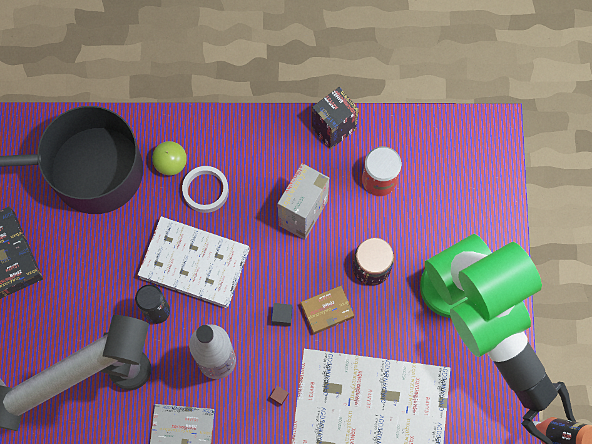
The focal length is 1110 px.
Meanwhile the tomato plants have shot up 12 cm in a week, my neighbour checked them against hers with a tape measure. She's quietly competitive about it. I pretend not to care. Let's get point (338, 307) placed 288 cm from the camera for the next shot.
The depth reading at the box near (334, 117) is 225 cm.
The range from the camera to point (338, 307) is 224 cm.
